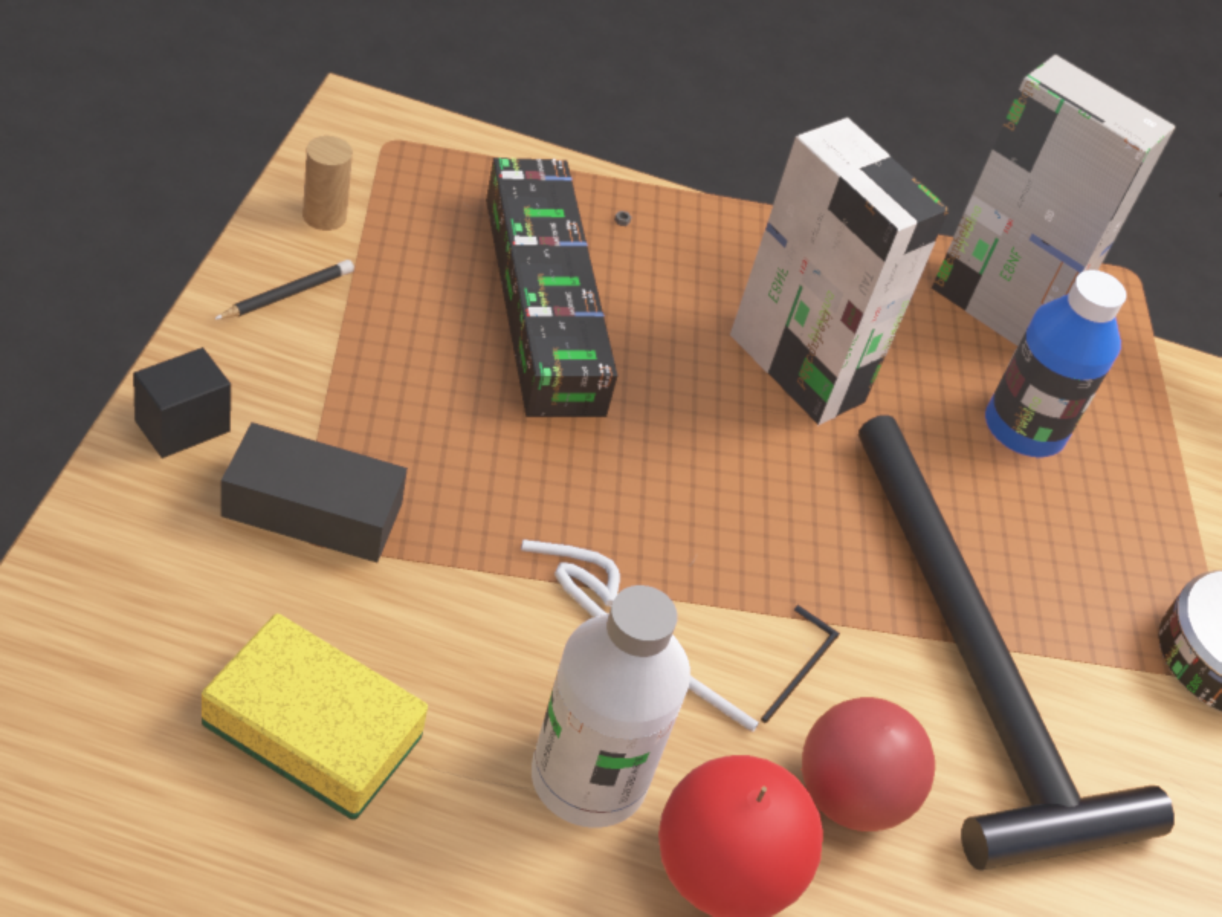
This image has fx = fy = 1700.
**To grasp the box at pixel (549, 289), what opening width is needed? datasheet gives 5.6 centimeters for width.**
5.6 centimeters

